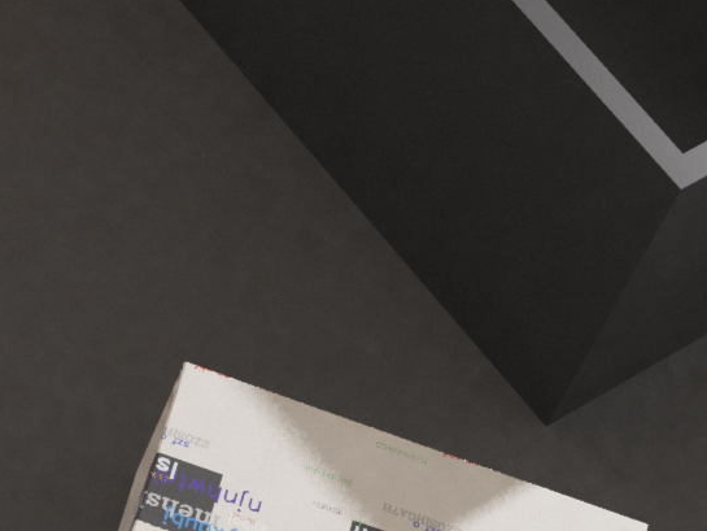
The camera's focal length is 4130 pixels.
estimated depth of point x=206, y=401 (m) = 1.59
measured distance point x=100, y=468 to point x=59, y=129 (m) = 0.17
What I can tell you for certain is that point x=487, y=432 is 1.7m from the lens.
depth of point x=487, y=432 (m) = 1.7
